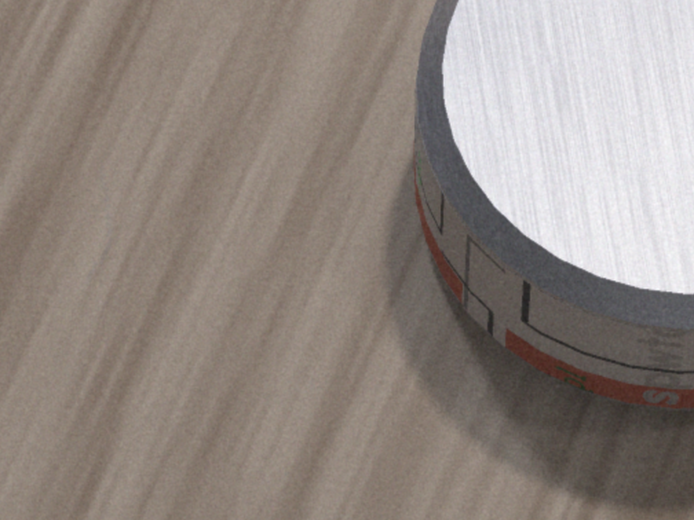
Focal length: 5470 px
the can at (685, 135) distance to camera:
0.844 m.
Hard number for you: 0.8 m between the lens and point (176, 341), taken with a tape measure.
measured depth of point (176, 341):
0.8 m.
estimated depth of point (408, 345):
0.8 m.
